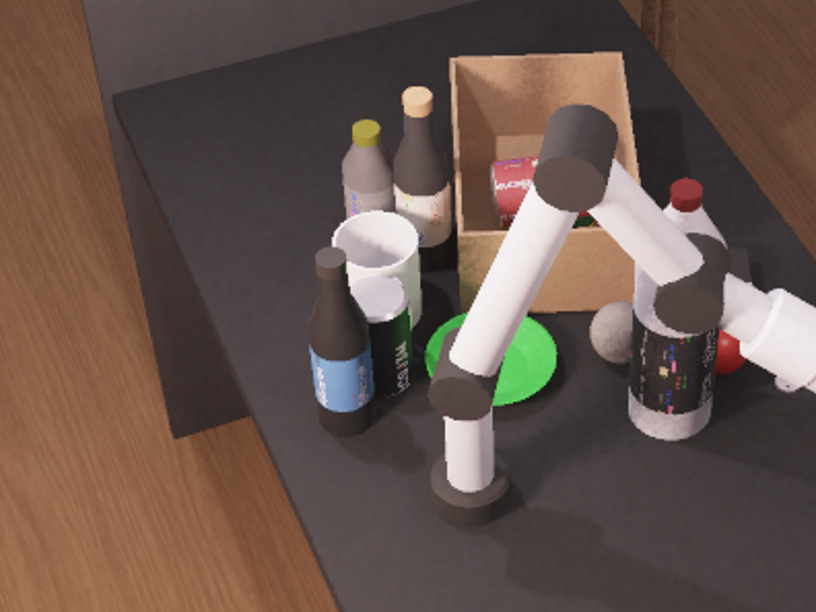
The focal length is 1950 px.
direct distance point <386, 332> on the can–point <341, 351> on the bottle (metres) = 0.07
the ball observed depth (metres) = 2.05
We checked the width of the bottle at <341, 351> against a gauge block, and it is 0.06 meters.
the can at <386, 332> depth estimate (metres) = 2.09
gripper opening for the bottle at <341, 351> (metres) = 0.06
